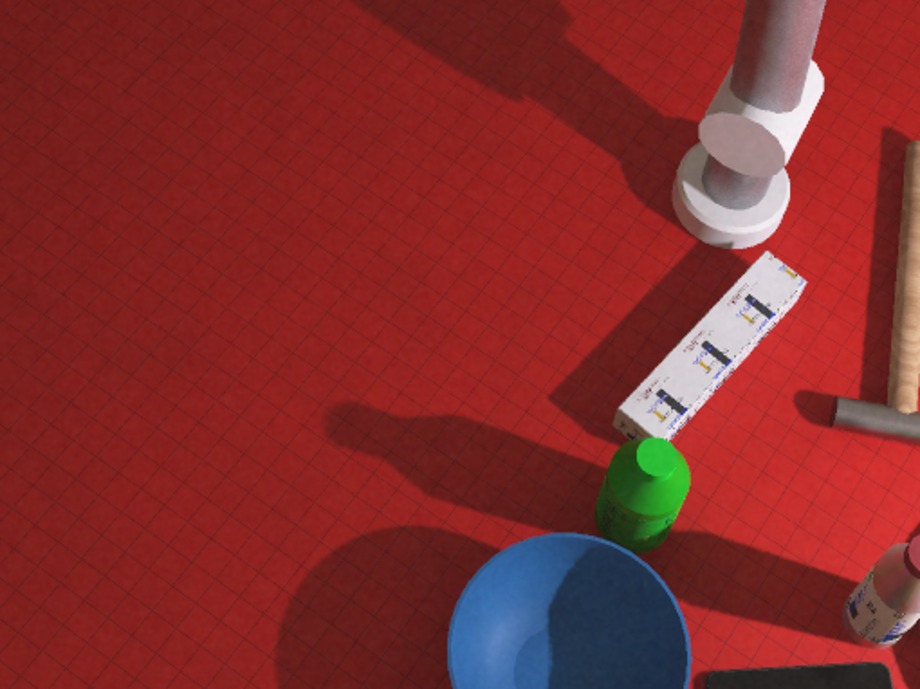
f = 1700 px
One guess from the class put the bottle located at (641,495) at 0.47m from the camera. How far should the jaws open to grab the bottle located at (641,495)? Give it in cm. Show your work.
Depth ≈ 124.7 cm
Edge pixels: (605, 476), (679, 510)
Apparent size = sqrt((679 - 605)^2 + (510 - 476)^2) = 81 px
Physical size = depth * apparent size / focal length = 124.7 * 81 / 1700 = 5.9 cm
